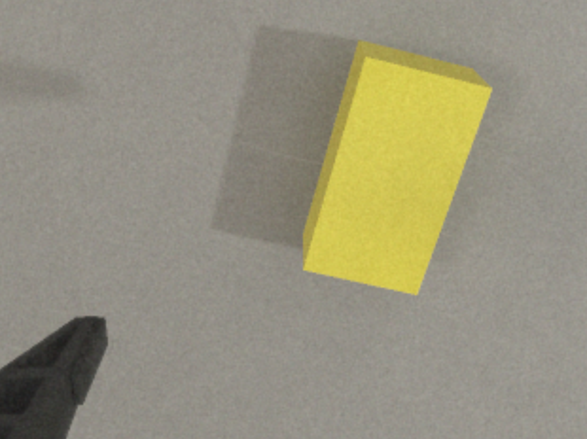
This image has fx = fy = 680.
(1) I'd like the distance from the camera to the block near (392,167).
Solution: around 19.3 centimeters
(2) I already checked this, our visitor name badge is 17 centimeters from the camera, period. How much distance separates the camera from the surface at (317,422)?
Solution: around 26.4 centimeters
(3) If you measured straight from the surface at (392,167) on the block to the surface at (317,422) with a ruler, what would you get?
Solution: around 11.6 centimeters
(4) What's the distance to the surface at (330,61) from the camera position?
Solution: around 20.2 centimeters
